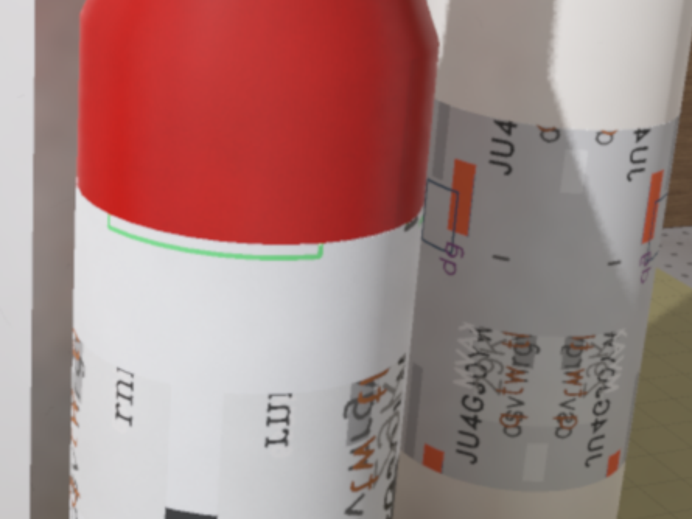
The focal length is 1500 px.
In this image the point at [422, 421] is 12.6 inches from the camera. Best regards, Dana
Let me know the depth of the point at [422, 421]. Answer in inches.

12.6

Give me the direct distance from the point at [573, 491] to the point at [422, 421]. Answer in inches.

1.4

